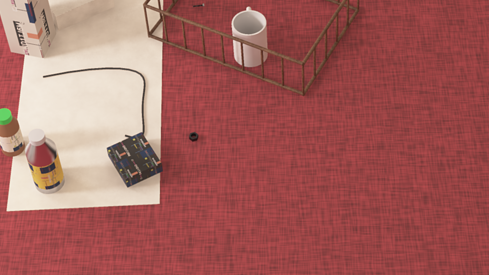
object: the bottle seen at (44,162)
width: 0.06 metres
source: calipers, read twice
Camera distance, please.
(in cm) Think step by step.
True size ≈ 6.0 cm (as stated)
Endpoints: (29, 165), (58, 156)
Apparent size = √((58 - 29)² + (165 - 156)²) = 30 px
Focal length ≈ 1210 px
Distance from the camera = focal length × true size / apparent size = 1210 × 6.0 / 30 = 242.0 cm
